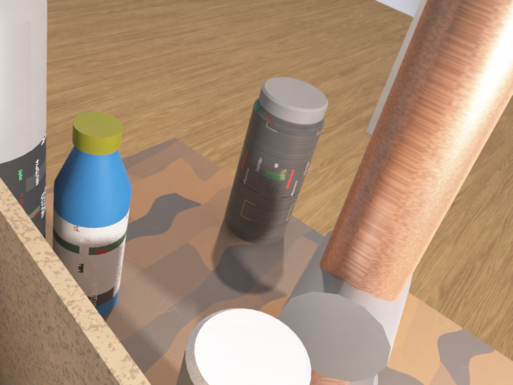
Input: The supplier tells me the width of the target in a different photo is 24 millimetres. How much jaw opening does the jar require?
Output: approx. 61 millimetres
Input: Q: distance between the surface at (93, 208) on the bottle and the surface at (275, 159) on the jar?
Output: approx. 171 millimetres
